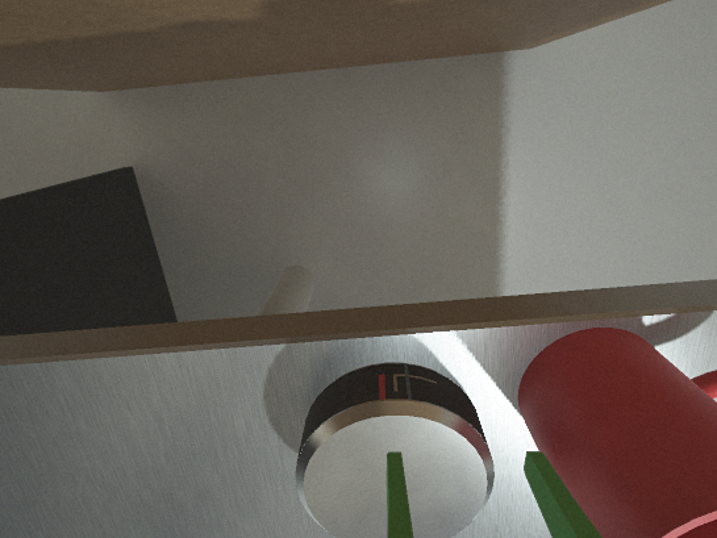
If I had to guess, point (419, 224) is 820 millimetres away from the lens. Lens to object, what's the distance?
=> Point (419, 224) sits about 1054 millimetres away.
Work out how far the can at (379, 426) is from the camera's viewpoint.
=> I'd say 168 millimetres.
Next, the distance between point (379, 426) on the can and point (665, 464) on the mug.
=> About 93 millimetres apart.
